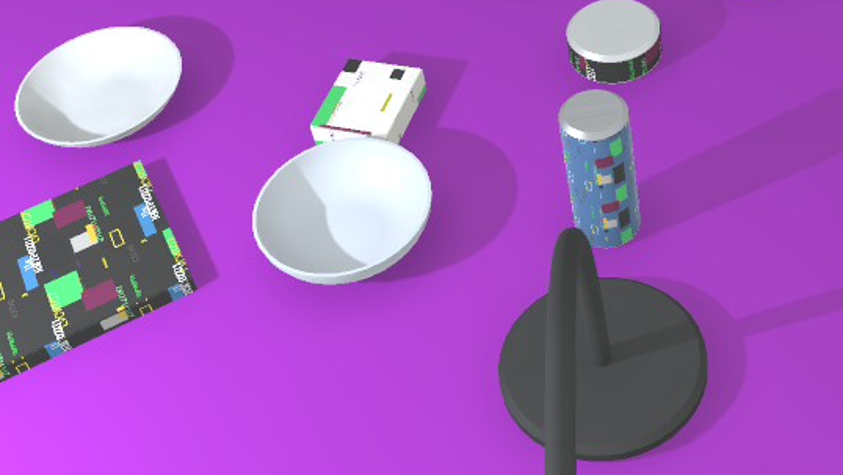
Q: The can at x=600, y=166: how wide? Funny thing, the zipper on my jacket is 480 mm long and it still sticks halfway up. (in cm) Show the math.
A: Depth ≈ 106.3 cm
Edge pixels: (568, 173), (633, 163)
Span in the image = √((633 − 568)² + (173 − 163)²) = 66 px
Focal length ≈ 1400 px
Actual span = depth × span in the image / focal length = 106.3 × 66 / 1400 = 5.0 cm
